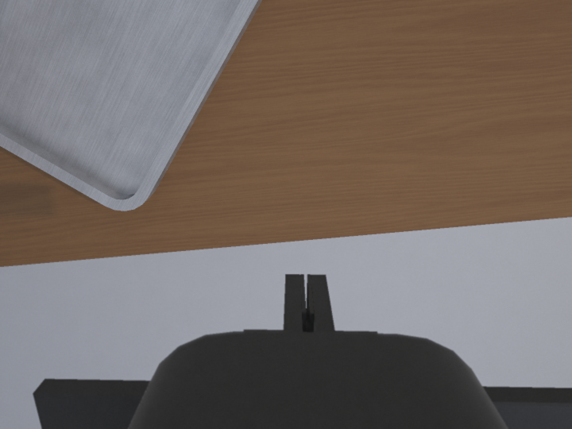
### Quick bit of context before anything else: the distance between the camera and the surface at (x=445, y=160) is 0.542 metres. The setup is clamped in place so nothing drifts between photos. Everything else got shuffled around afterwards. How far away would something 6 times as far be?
3.252 metres

